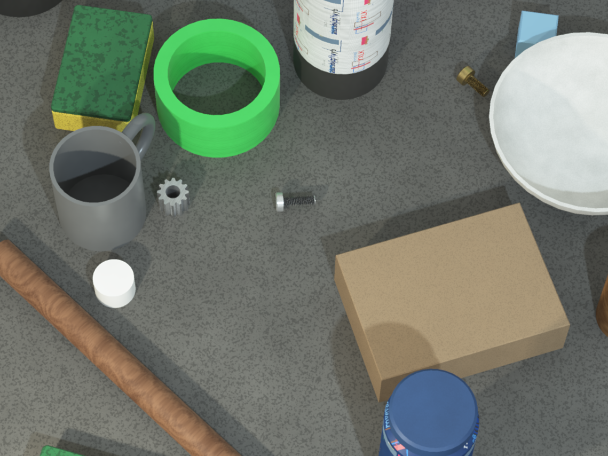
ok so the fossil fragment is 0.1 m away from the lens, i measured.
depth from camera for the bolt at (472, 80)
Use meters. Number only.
1.62

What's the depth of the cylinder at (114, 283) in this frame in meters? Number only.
1.53

